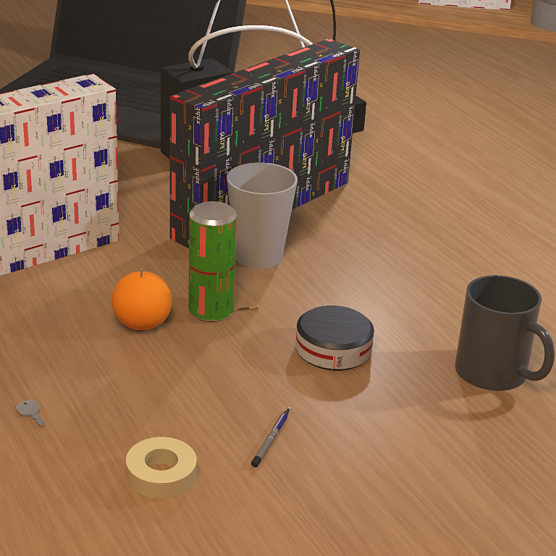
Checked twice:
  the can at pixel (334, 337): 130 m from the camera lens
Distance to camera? Roughly 128.1 cm. The 130 m figure must have the wrong number or unit.
